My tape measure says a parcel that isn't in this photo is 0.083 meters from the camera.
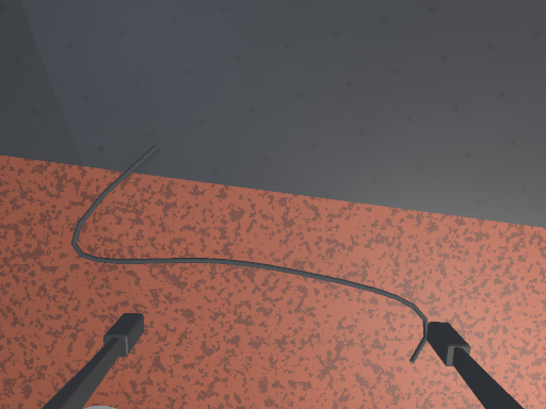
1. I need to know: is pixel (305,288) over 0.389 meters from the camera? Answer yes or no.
No.
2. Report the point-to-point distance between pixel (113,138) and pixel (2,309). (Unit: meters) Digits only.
0.142
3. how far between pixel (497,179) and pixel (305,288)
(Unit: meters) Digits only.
0.165
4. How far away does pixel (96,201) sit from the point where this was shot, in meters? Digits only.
0.257
